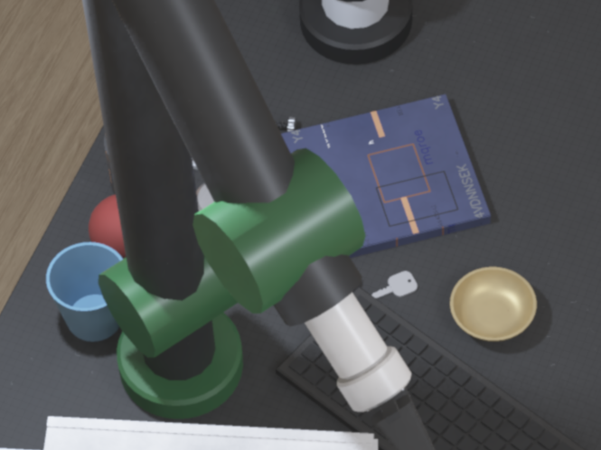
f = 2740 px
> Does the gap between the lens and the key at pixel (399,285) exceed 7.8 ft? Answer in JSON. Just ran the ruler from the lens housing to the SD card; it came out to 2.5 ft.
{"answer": true}
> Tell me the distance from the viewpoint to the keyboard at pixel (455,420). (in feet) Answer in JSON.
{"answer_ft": 9}
